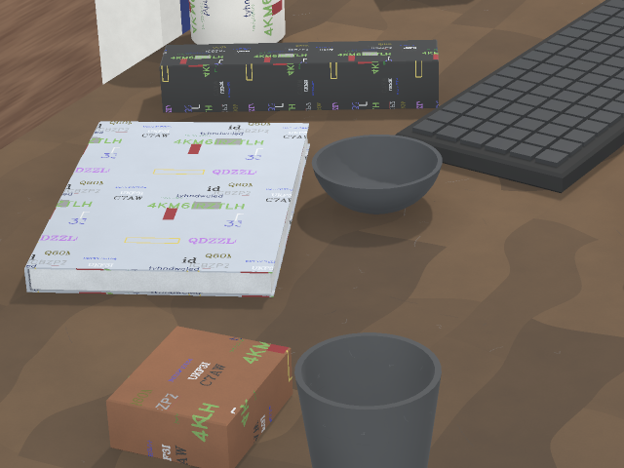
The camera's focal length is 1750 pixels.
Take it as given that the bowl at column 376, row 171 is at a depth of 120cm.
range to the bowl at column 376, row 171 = 120cm
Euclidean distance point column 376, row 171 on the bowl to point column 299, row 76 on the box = 14.2cm
